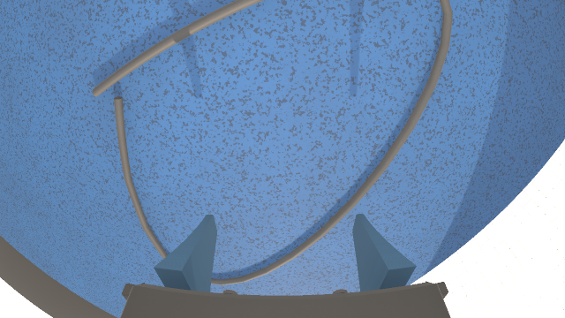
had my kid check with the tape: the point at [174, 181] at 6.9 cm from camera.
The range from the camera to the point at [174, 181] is 6.9 cm.
